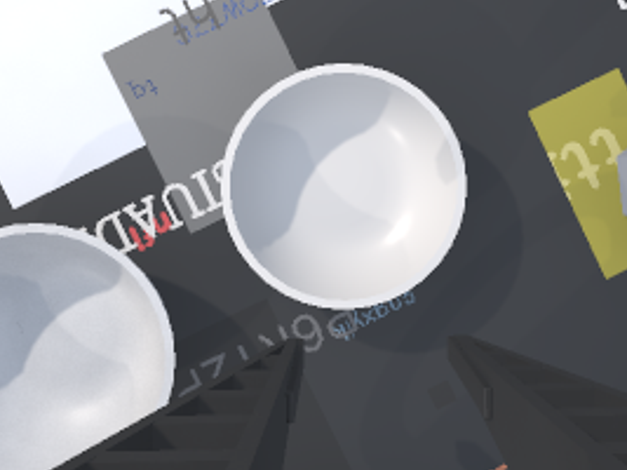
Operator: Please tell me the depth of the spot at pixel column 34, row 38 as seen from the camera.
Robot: 20.1 centimeters
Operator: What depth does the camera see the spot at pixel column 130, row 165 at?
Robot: 20.7 centimeters
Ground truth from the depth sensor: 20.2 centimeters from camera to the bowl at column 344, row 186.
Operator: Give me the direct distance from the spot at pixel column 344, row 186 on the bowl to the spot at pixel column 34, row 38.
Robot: 12.7 centimeters
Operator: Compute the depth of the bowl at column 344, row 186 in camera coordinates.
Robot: 20.2 centimeters
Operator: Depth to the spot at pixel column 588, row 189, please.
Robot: 20.5 centimeters
